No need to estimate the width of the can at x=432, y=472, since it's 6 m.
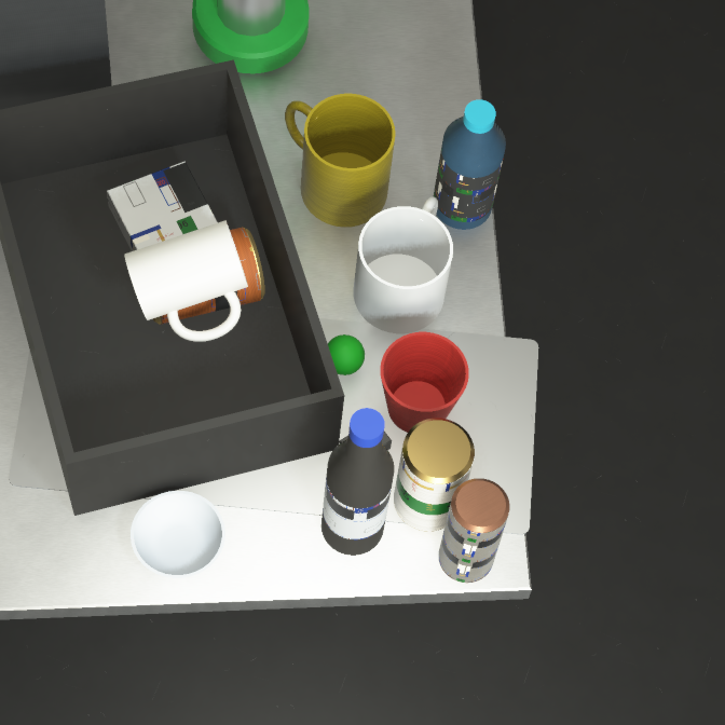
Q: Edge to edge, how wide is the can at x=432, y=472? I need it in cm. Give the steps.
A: 6 m can't be right, so I'll go by the picture.
Distance ~ 195.2 cm
Edges: (398, 467), (465, 481)
Apparent size = sqrt((465 - 398)**2 + (481 - 467)**2) = 68 px
Focal length ~ 2150 px
Actual size = distance * apparent size / focal length = 195.2 * 68 / 2150 = 6.2 cm
